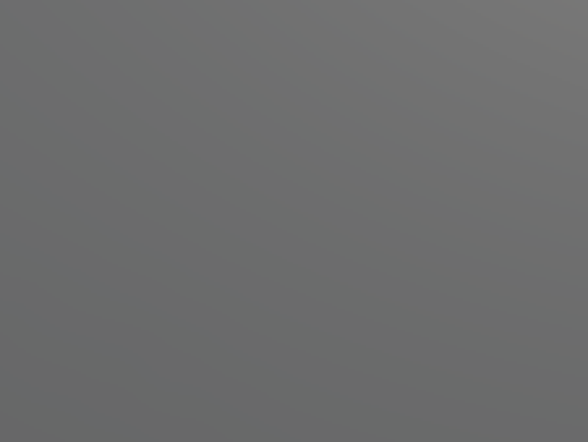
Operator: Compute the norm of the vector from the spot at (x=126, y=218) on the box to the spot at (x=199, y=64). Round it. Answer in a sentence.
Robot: The spot at (x=126, y=218) on the box and the spot at (x=199, y=64) are 2 cm apart.
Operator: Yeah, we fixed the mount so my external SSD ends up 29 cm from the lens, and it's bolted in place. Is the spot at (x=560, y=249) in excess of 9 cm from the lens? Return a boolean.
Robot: True
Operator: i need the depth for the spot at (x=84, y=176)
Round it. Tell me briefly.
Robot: The spot at (x=84, y=176) sits 11 cm from the camera.
